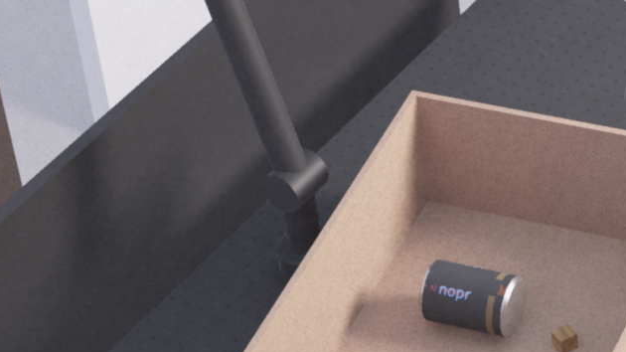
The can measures 0.07 m across.
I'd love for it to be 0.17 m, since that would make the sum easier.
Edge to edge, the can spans 0.07 m.
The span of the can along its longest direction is 0.12 m.
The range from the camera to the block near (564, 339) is 3.49 m.
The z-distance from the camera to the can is 3.49 m.
